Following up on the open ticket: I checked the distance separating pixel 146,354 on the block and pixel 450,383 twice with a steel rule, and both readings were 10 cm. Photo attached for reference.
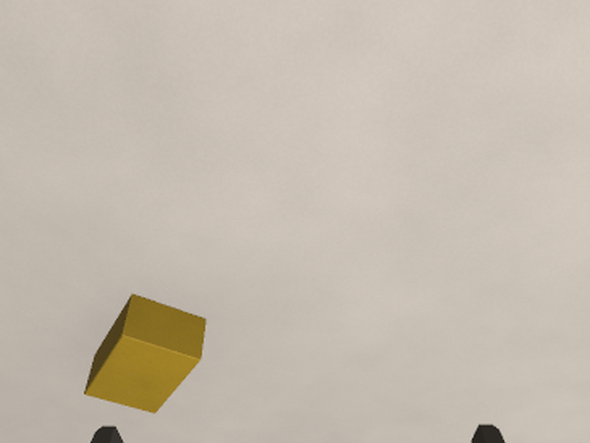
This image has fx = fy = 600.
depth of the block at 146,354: 16 cm
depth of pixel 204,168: 13 cm
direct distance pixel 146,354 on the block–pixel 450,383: 10 cm
